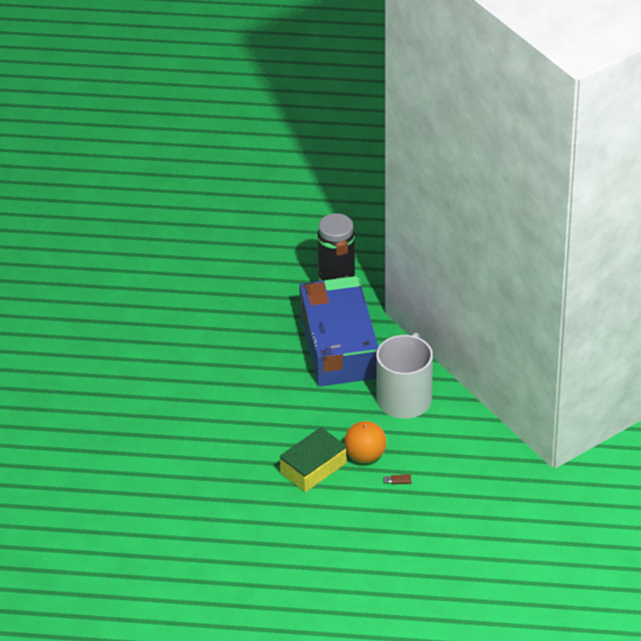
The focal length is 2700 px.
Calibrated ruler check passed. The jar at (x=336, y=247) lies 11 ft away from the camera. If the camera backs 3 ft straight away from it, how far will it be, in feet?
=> 14
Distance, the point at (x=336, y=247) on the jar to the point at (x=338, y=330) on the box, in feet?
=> 0.4
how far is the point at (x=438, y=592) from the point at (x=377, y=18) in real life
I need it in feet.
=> 3.5
